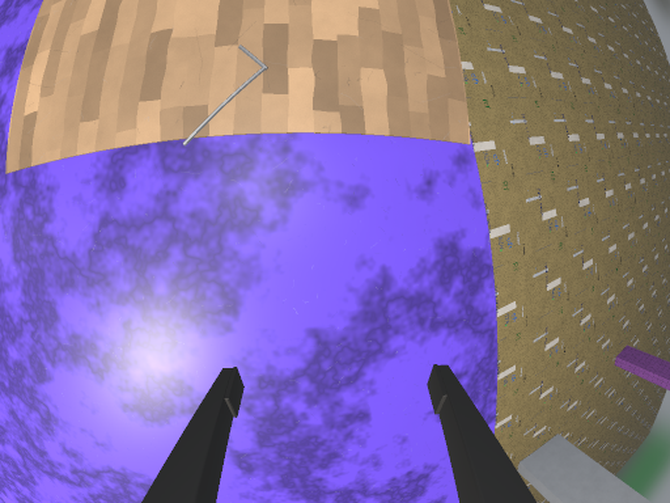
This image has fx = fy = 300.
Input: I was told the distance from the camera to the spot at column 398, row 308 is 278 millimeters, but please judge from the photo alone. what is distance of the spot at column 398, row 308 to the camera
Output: Its depth is about 241 millimeters.
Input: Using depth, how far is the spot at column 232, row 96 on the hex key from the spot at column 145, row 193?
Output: ~95 millimeters
